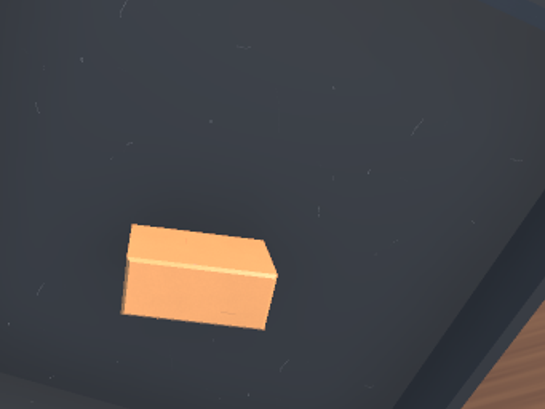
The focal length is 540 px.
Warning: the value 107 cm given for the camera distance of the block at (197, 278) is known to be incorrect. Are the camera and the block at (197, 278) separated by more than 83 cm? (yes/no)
no
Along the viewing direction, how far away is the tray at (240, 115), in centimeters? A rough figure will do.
22 cm
